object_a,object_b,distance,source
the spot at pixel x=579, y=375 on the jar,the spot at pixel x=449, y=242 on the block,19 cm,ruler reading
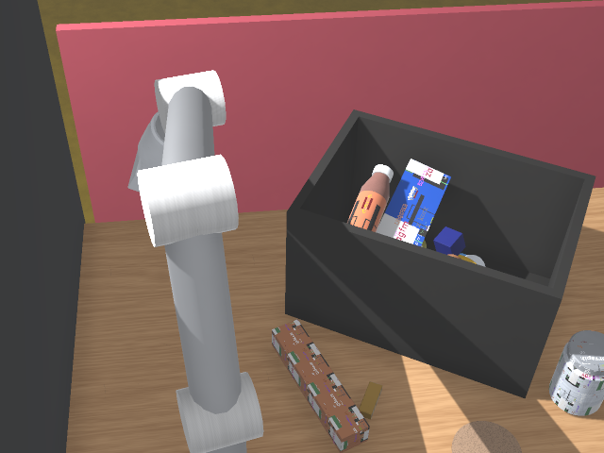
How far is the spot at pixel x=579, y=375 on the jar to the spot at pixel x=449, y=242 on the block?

19 cm

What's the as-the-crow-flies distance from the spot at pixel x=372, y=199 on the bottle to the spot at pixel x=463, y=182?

roughly 14.6 cm

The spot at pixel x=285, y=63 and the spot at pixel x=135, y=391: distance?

roughly 49.2 cm

